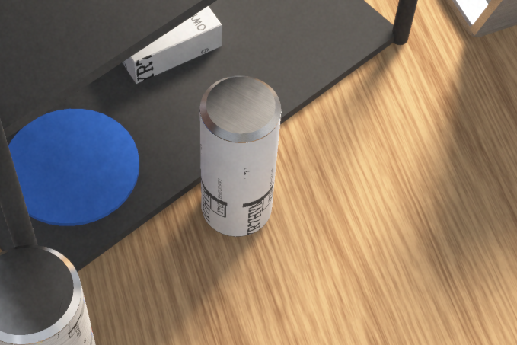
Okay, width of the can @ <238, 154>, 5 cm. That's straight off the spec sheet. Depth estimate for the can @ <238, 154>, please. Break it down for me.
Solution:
Actual span = 5.0 cm (your figure)
Endpoints: (200, 156), (276, 156)
Span in pixels = 276 - 200 = 76 px
Focal length ~ 1080 px
Distance from the camera = focal length * actual span / span in pixels = 1080 * 5.0 / 76 = 71.1 cm
